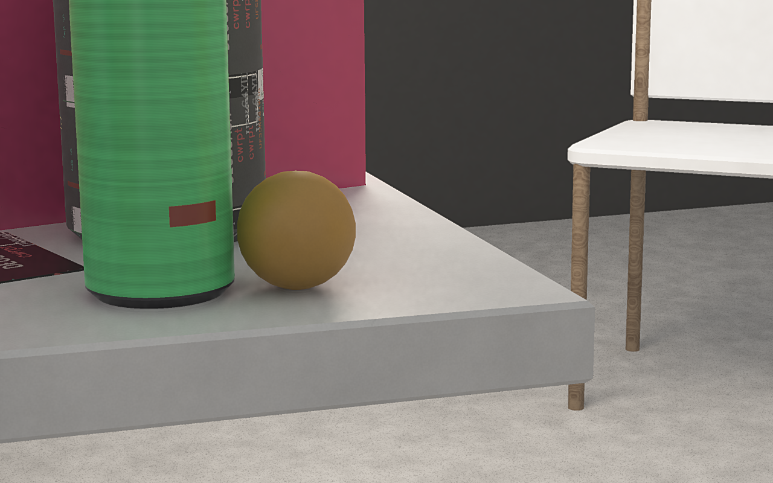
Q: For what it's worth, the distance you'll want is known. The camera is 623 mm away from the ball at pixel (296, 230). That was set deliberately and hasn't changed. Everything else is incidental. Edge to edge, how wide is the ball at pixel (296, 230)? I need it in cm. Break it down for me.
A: Distance: about 62.3 cm (your figure)
Opposite edges: (237, 230), (355, 230)
Apparent size = 355 - 237 = 118 px
Focal length: about 1350 px
Real size = distance * apparent size / focal length = 62.3 * 118 / 1350 = 5.4 cm
